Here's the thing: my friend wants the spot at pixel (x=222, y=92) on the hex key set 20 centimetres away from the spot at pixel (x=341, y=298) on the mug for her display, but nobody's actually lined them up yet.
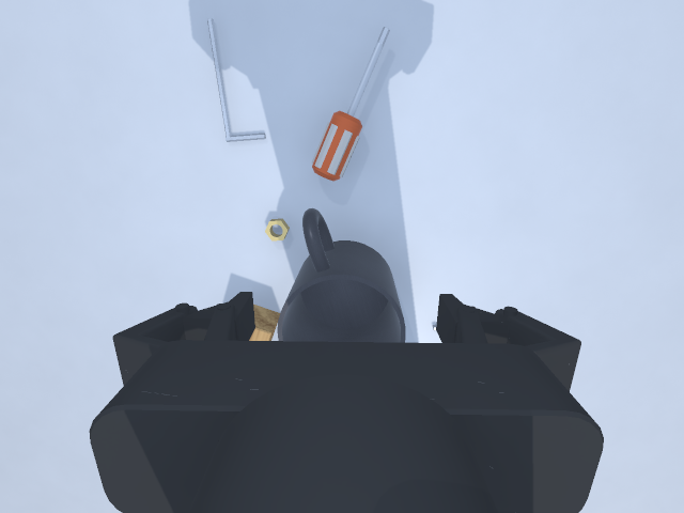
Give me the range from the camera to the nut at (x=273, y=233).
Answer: 28.6 centimetres
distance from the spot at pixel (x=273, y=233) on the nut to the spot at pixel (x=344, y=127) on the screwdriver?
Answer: 10 centimetres
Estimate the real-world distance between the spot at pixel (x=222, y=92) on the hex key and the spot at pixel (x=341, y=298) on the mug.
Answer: 18.2 centimetres
